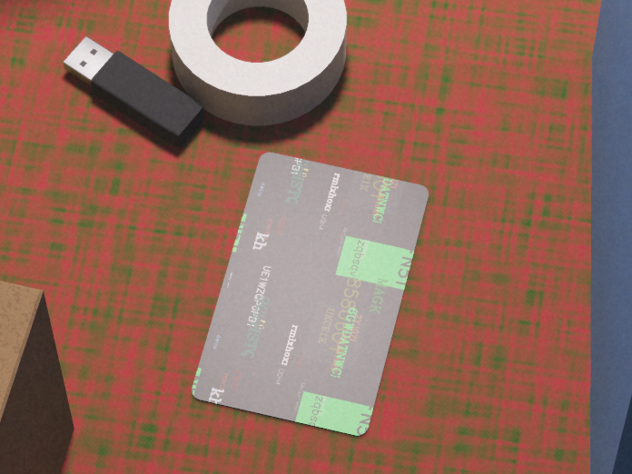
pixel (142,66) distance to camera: 84.3 cm
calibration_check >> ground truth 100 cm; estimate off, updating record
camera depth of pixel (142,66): 100 cm
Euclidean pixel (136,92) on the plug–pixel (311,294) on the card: 10.2 cm
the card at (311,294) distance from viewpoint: 96.8 cm
